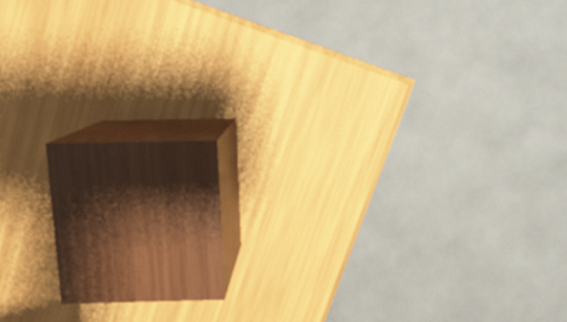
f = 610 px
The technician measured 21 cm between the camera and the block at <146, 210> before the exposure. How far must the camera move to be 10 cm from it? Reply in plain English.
That comes to 11 cm.

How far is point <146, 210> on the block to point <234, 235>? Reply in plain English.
A straight line from point <146, 210> on the block to point <234, 235> would be 5 cm long.

